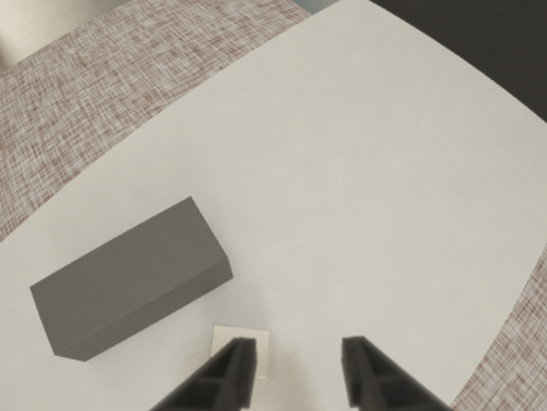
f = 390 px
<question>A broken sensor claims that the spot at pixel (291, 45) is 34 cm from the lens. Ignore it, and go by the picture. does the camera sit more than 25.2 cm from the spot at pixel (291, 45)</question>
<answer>Yes.</answer>
